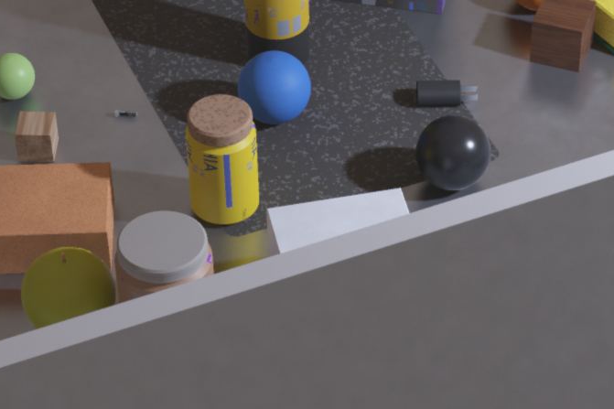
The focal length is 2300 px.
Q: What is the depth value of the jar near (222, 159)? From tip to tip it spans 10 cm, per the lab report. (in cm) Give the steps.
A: Real size = 10.0 cm, as given
Opposite edges: (218, 94), (225, 223)
Size in the image = √((225 − 218)² + (223 − 94)²) = 129 px
Depth = focal length × real size / size in the image = 2300 × 10.0 / 129 = 178.3 cm
